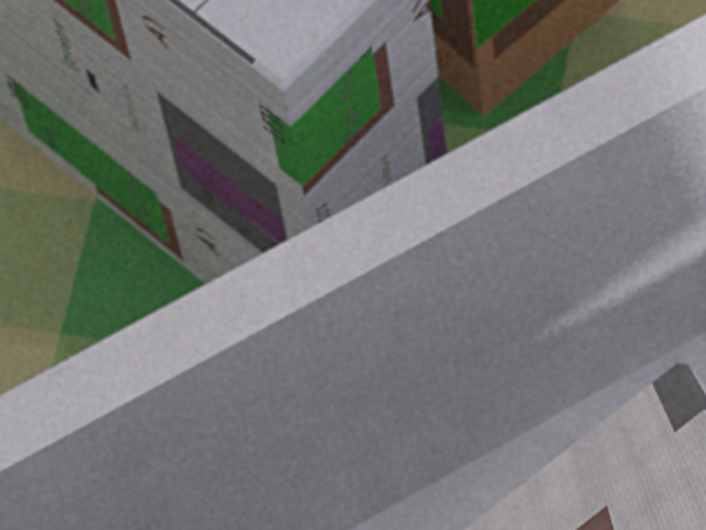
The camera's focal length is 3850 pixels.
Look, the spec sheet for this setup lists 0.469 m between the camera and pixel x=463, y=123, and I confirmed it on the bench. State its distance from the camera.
0.469 m.

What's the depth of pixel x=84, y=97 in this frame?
0.441 m.

